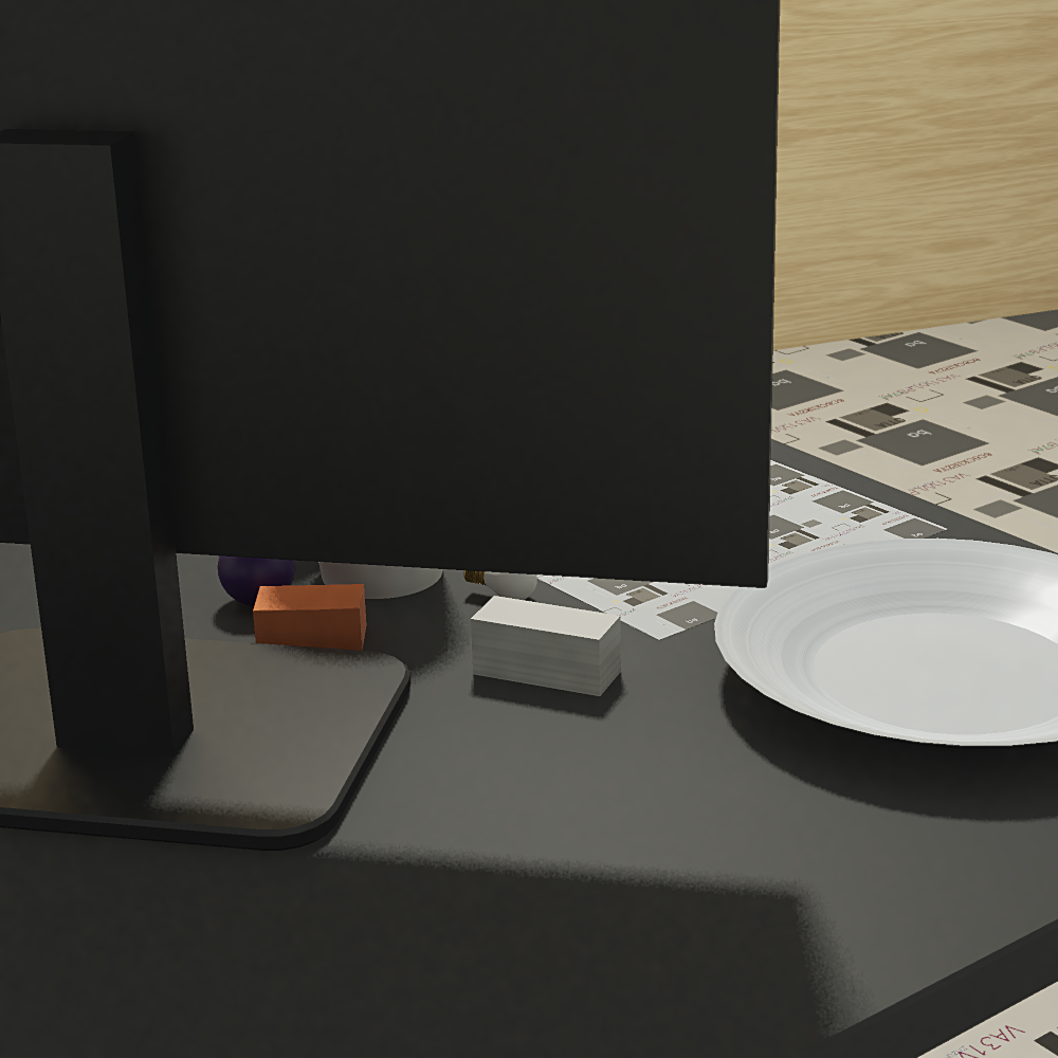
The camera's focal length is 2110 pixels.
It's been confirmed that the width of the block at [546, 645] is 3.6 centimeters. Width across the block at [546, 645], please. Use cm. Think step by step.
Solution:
Physical size = 3.6 cm (your figure)
Answer: 3.6 cm
